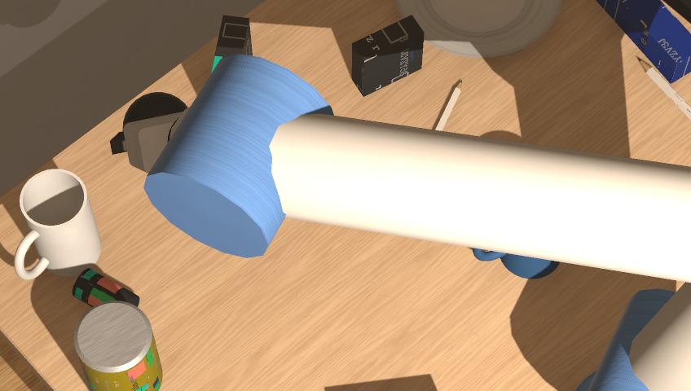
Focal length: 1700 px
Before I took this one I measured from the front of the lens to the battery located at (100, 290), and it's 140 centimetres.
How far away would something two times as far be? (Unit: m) 2.8 m
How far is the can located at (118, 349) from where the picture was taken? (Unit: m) 1.31 m
